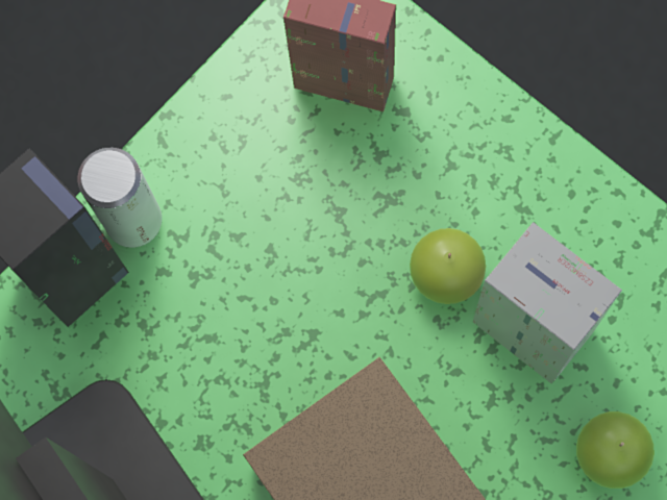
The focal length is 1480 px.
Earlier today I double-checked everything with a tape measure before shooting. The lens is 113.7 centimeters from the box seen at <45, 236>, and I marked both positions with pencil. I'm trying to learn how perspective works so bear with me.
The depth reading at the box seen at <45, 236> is 113.7 centimeters.
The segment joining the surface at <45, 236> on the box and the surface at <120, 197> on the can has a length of 10.3 centimeters.
